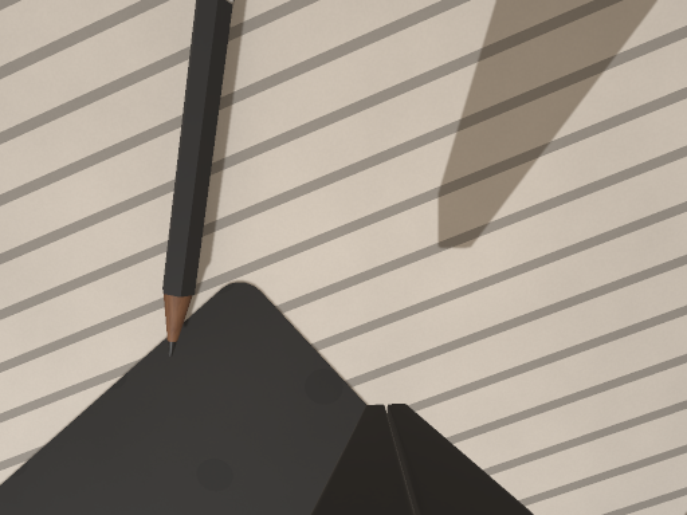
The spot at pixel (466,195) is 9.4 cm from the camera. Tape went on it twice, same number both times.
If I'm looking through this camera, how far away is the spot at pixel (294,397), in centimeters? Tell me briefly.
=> Depth: 10.3 cm.
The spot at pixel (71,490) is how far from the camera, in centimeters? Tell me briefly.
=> Depth: 10.9 cm.
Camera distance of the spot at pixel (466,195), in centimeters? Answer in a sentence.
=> The answer is 9.4 cm.
